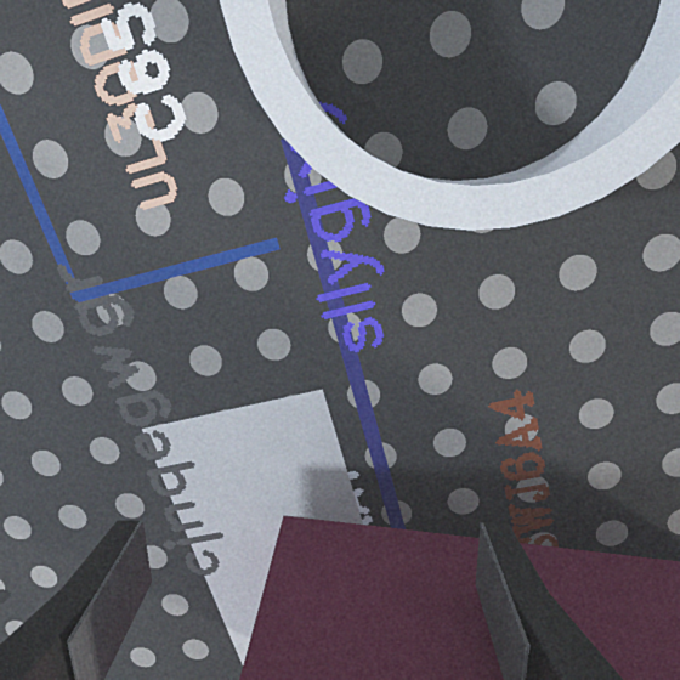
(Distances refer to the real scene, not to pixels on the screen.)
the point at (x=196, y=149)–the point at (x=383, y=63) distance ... 4.6 cm
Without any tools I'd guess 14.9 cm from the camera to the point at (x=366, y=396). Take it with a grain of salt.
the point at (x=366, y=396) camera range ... 13.7 cm
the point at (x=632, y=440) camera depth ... 13.6 cm
